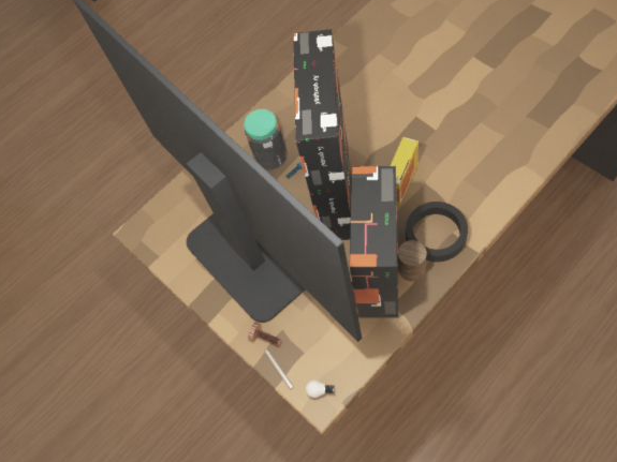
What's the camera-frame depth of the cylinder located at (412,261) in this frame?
Depth: 99.8 cm.

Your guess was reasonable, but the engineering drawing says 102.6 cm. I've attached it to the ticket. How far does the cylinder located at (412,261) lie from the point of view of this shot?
That's 102.6 cm.

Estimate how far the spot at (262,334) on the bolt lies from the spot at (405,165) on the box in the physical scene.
It comes to 36.6 cm.

